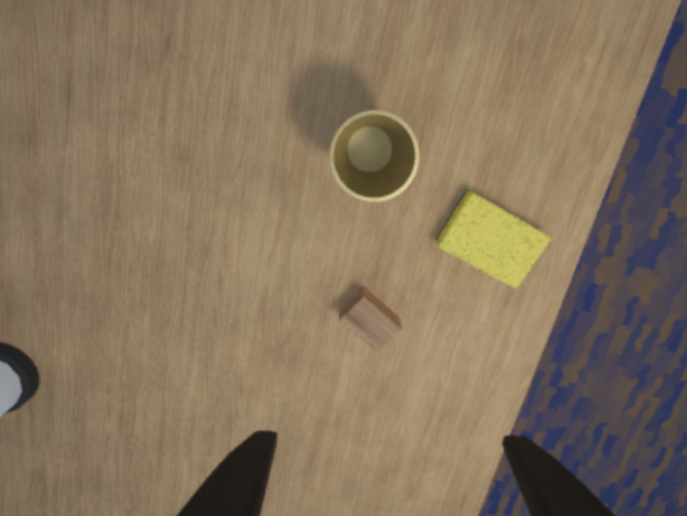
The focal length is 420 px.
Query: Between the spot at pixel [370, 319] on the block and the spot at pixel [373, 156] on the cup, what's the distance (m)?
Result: 0.181
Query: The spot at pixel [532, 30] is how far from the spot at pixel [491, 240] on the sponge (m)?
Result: 0.214
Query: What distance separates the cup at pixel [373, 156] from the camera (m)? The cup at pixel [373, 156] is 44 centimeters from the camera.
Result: 0.44
